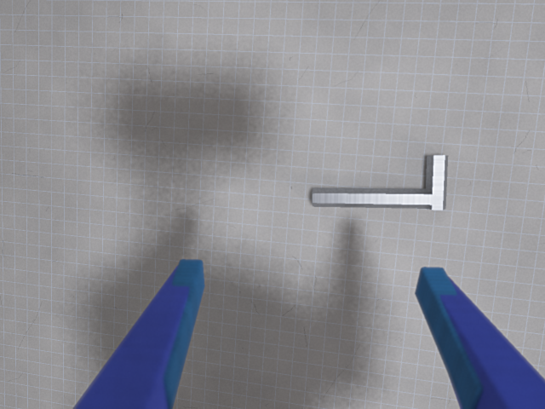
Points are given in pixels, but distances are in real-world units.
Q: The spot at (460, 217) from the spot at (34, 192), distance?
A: 23.4 centimeters
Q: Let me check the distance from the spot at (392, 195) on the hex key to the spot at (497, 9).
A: 9.8 centimeters
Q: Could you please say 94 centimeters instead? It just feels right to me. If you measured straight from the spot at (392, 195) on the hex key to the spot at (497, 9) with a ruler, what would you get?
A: 9.8 centimeters
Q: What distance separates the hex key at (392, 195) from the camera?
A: 20 centimeters
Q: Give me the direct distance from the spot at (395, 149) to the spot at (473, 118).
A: 3.9 centimeters
